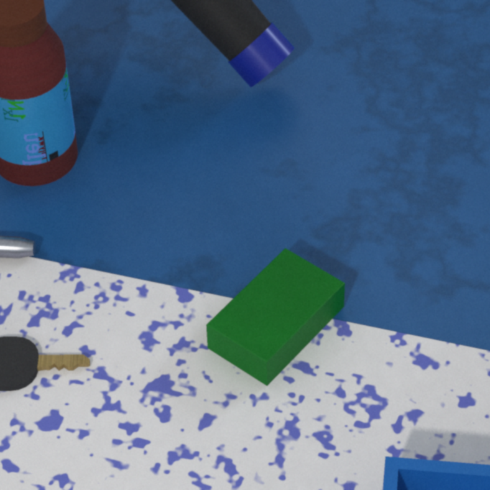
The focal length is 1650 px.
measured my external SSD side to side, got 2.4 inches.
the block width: 1.5 inches
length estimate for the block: 2.4 inches
